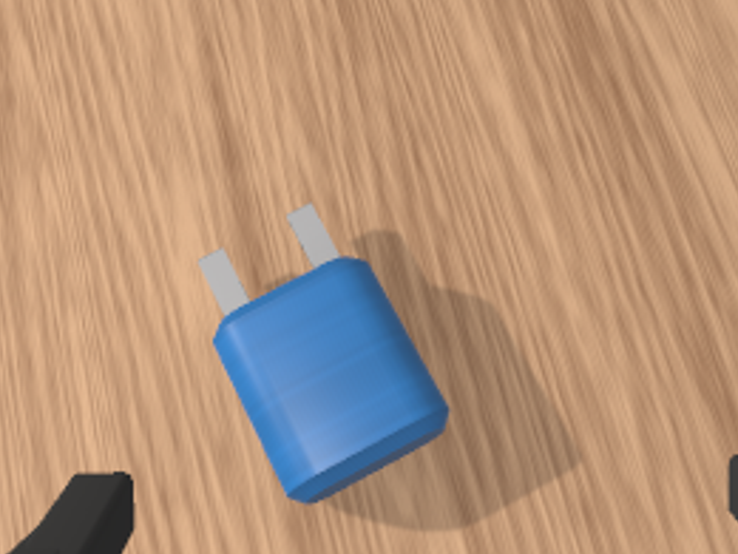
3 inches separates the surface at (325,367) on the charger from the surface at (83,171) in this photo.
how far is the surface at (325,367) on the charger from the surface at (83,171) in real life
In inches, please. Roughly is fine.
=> 3 inches
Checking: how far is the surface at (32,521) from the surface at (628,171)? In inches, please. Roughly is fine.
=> 6 inches
